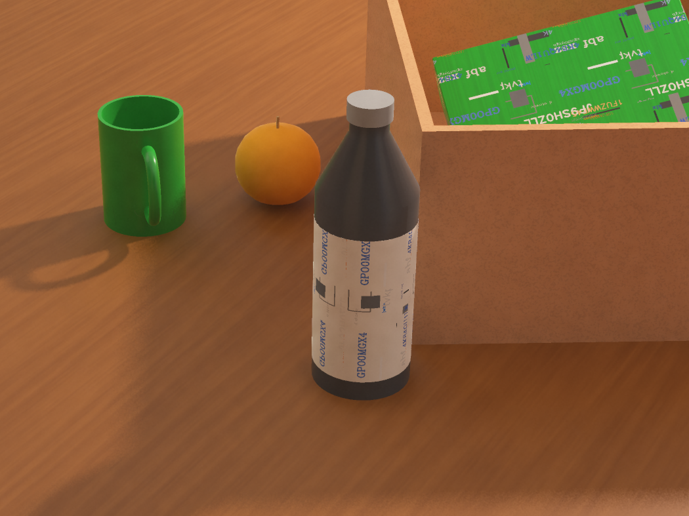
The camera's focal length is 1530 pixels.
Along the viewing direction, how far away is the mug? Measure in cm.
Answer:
121.3 centimetres
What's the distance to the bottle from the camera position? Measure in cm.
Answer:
98.7 centimetres
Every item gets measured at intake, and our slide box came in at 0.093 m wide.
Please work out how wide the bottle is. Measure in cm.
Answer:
6.7 centimetres
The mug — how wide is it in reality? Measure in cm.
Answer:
6.7 centimetres
